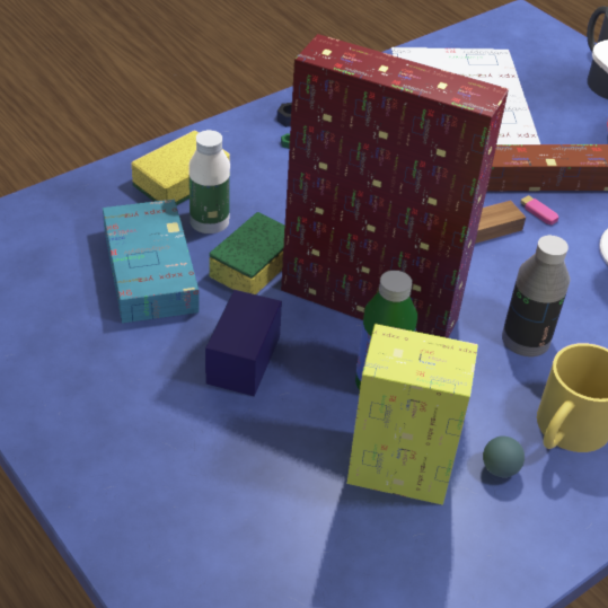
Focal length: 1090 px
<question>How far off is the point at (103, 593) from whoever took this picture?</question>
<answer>0.951 metres</answer>
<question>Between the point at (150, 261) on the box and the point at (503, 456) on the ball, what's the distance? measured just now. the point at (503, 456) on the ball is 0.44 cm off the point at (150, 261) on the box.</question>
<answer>About 0.44 metres, going by the photo. Is 0.44 cm a typo?</answer>
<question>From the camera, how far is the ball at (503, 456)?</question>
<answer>1.041 metres</answer>
